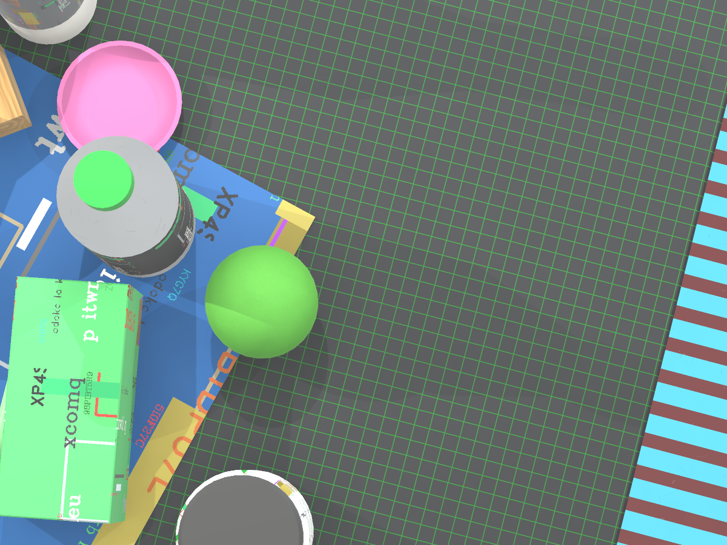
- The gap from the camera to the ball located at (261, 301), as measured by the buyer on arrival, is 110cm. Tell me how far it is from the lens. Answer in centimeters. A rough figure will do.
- I'll go with the given 110cm.
